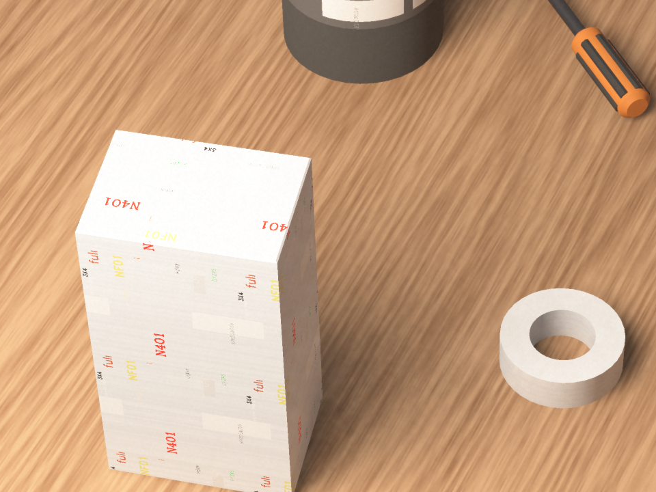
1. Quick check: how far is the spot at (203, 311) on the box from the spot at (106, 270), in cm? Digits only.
4.6
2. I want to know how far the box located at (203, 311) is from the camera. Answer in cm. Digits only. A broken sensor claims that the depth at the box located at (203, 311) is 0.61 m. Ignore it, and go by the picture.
115.6
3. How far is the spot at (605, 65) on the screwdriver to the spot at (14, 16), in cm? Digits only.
33
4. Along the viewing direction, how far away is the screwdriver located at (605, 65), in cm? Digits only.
140.9
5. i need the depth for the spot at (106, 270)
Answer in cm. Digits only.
115
